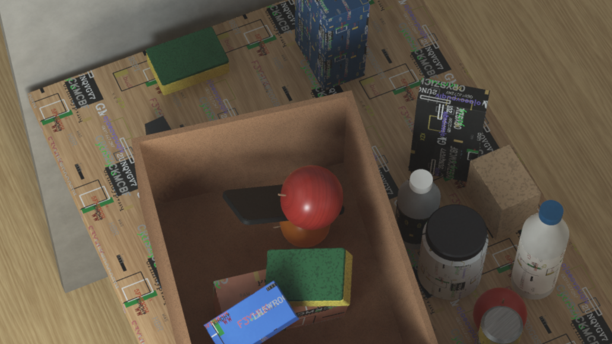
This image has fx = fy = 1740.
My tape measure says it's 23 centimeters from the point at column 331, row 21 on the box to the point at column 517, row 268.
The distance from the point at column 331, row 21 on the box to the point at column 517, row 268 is 23 centimeters.
